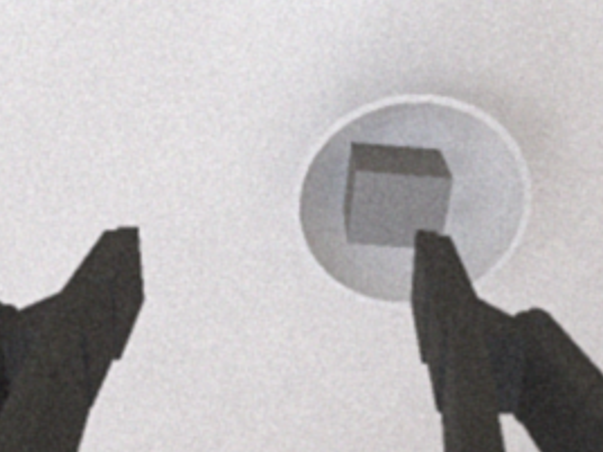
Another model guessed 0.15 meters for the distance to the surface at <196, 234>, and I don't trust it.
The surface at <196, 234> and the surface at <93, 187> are 0.05 meters apart.
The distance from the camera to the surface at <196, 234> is 0.32 meters.
